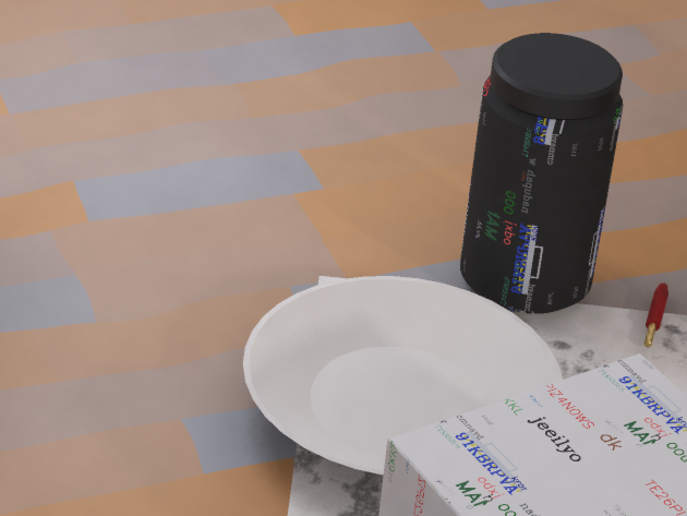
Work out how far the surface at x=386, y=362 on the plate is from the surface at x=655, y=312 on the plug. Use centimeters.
15.2

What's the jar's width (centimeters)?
6.9

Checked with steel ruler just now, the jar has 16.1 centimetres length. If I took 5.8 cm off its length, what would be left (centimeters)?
10.3

